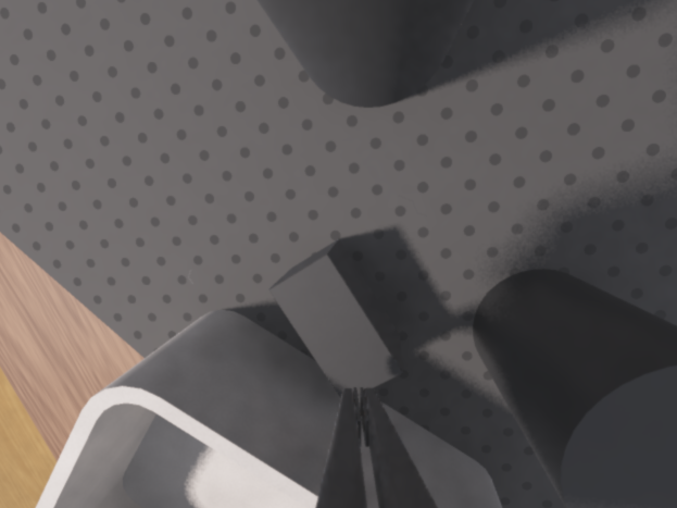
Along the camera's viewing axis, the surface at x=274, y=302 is 0.17 m out.
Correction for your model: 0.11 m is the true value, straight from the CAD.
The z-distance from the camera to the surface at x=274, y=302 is 0.11 m.
